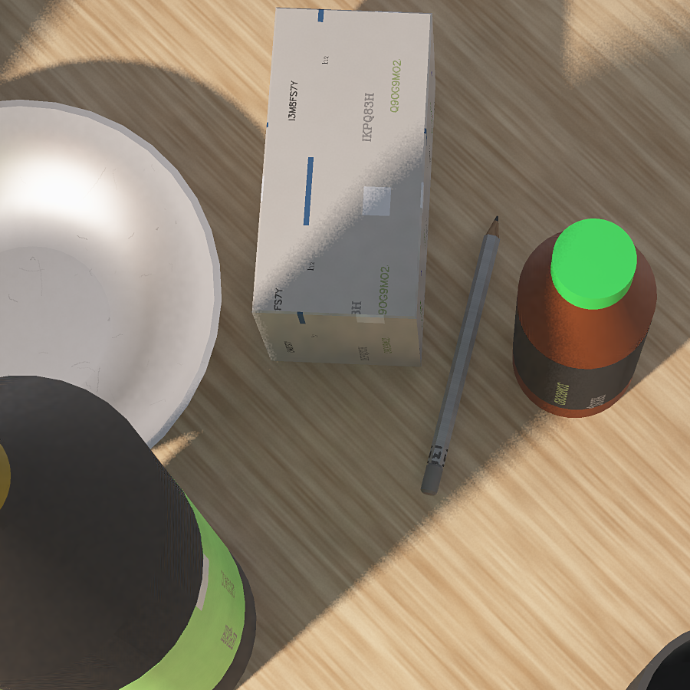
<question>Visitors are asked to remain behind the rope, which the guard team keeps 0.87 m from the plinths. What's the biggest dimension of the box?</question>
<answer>approx. 0.146 m</answer>
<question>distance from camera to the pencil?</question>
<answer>approx. 0.767 m</answer>
